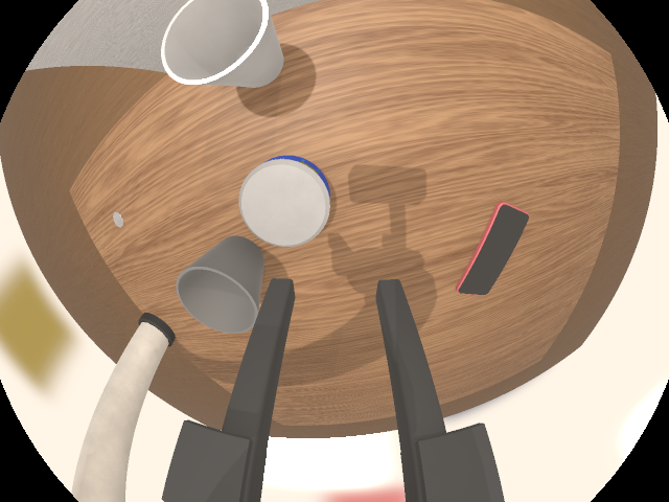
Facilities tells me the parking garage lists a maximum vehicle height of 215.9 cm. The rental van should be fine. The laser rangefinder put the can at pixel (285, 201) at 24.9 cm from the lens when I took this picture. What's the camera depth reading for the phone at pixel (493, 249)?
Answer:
roughly 32.9 cm
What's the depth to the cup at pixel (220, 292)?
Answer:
roughly 32.3 cm
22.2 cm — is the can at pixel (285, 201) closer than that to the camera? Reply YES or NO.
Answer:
NO
